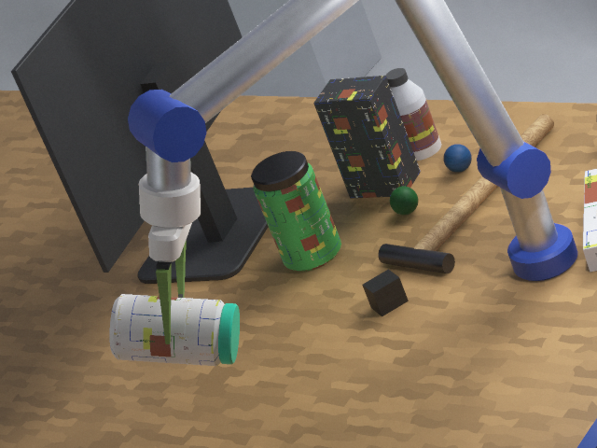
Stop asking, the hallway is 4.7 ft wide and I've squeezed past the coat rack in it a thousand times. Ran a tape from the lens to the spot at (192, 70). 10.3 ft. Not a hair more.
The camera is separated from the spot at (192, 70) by 10.3 ft.
